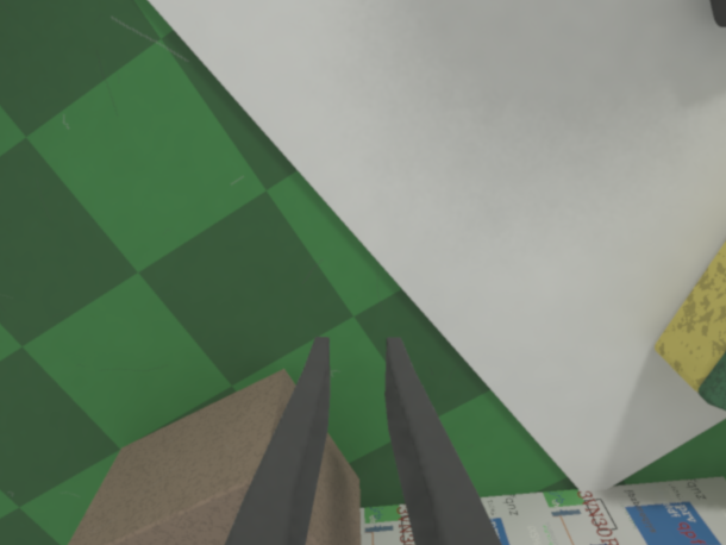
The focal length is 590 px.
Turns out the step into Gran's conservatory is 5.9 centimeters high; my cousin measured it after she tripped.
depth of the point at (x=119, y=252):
19.6 centimeters.
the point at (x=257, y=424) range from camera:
18.6 centimeters.
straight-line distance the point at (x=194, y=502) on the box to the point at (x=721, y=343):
16.2 centimeters.
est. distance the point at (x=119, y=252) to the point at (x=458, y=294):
11.4 centimeters.
